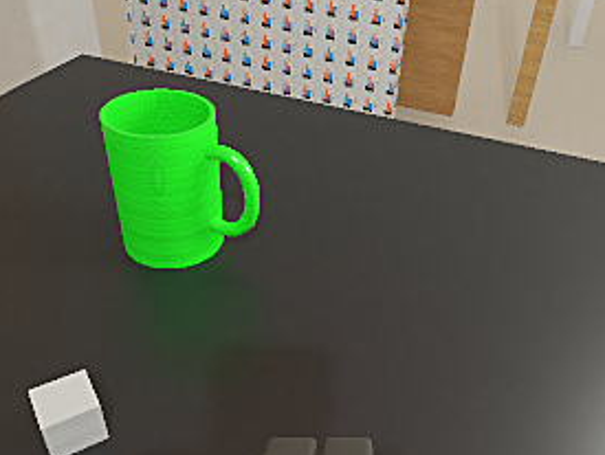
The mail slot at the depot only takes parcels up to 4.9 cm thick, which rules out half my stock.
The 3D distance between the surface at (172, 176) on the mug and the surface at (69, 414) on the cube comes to 15.8 cm.
